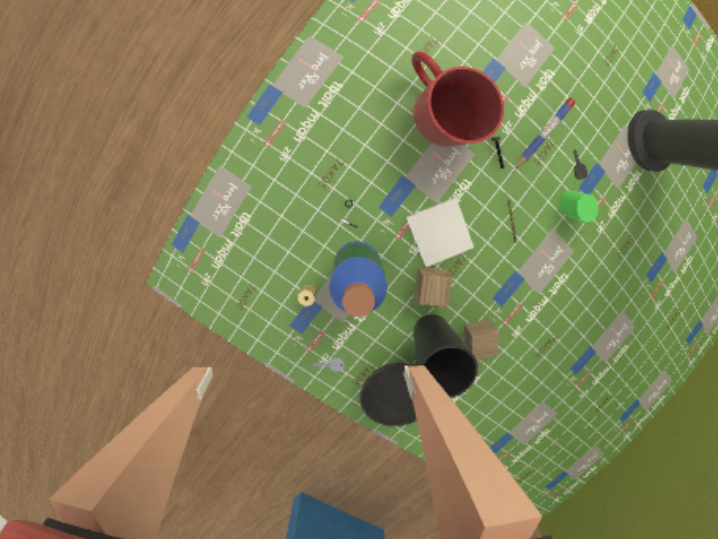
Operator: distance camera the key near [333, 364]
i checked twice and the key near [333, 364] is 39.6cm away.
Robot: 39.6cm
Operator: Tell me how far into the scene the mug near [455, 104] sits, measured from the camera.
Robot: 32.5cm
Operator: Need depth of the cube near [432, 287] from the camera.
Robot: 34.6cm
